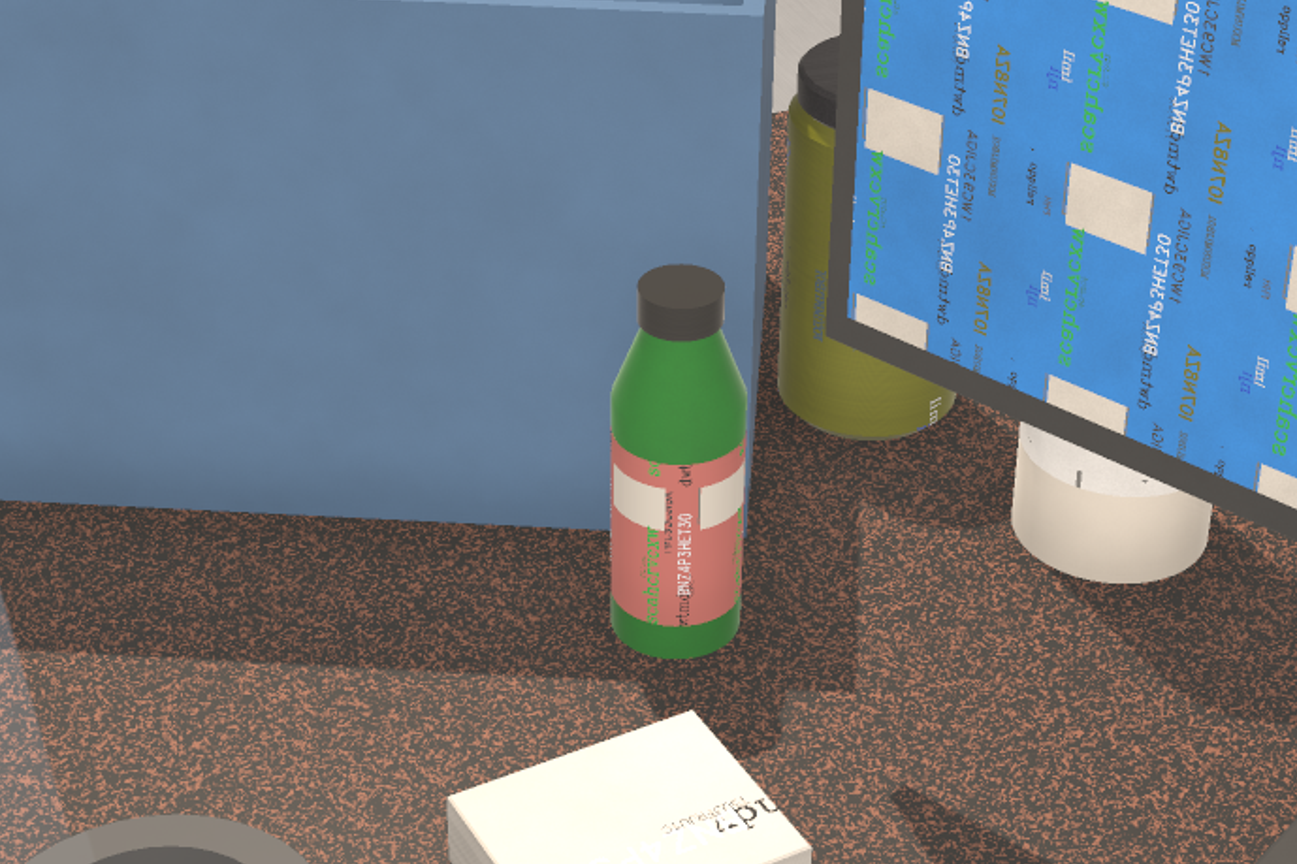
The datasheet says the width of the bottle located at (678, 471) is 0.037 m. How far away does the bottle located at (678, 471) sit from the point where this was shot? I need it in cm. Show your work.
Actual size = 3.7 cm (as stated)
Edges: (612, 459), (744, 462)
Size in pixels = √((744 − 612)² + (462 − 459)²) = 132 px
Focal length ≈ 2690 px
Depth = focal length × actual size / size in pixels = 2690 × 3.7 / 132 = 75.4 cm
